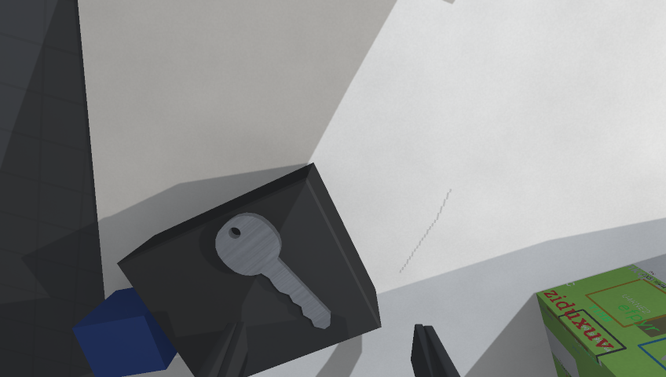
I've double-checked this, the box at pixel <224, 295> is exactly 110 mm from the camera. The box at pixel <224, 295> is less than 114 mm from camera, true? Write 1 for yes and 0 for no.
1
